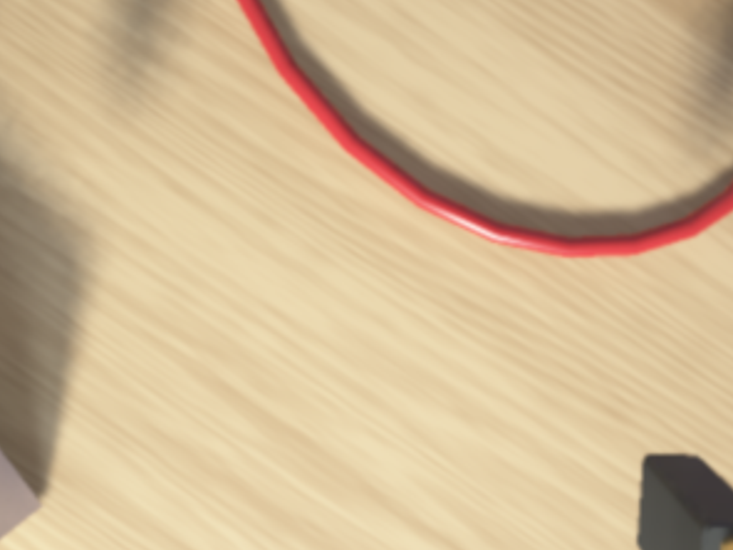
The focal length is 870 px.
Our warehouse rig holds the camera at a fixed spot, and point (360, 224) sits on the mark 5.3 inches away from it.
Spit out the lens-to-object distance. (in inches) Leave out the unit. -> 5.3
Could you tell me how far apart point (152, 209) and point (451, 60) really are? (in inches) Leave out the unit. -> 2
